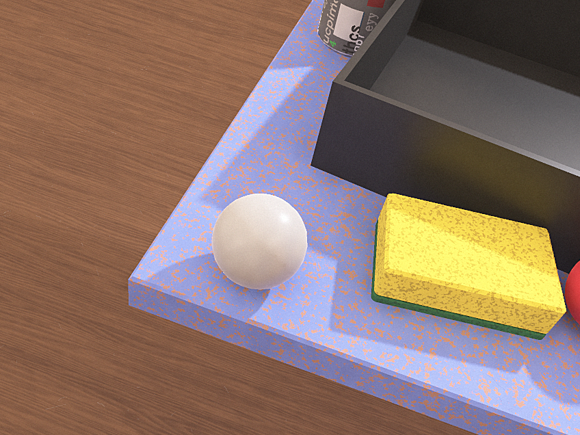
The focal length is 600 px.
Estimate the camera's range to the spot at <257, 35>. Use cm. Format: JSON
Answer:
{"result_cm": 216.6}
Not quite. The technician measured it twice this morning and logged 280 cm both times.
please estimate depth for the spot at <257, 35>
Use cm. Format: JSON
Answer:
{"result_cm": 280}
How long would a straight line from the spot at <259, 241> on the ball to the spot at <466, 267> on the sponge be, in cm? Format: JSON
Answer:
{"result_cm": 16.8}
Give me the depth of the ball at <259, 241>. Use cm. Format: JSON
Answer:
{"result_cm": 42.3}
